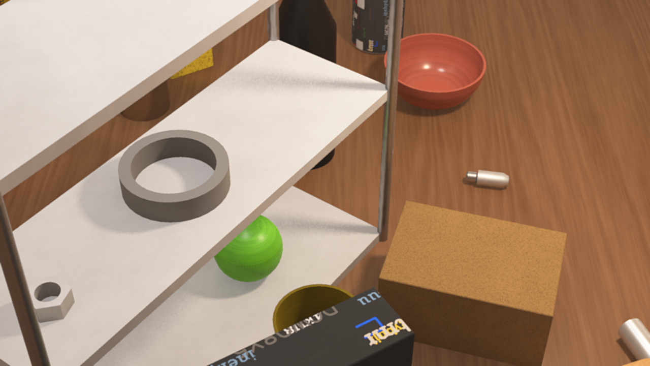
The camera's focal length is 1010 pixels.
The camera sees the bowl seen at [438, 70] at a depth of 139.1 centimeters.
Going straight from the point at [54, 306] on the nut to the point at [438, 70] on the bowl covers 75.5 centimeters.
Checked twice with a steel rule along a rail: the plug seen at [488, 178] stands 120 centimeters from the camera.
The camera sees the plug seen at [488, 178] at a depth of 120 centimeters.
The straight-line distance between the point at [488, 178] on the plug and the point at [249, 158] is 38.3 centimeters.
